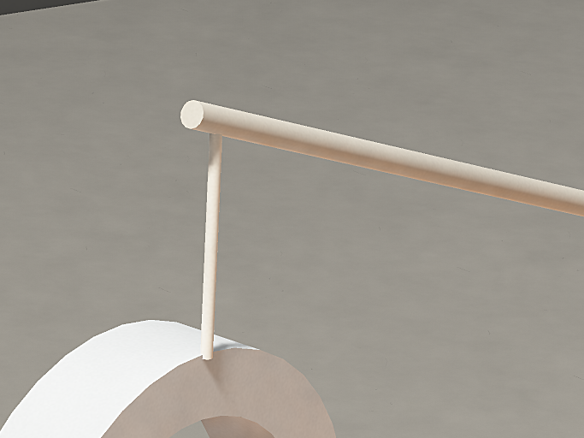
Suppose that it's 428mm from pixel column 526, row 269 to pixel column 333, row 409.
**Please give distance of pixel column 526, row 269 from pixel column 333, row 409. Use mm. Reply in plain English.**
It comes to 428mm.

